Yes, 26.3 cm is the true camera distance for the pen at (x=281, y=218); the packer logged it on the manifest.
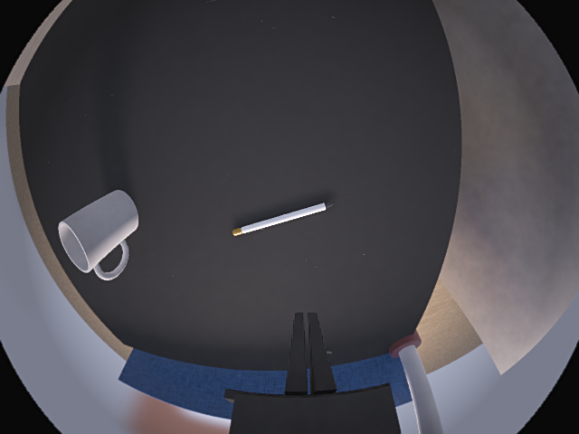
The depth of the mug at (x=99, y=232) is 18.2 cm.
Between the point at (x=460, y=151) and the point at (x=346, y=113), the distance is 21 cm.
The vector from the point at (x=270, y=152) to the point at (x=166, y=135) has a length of 15.3 cm.
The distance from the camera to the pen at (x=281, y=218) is 26.3 cm.
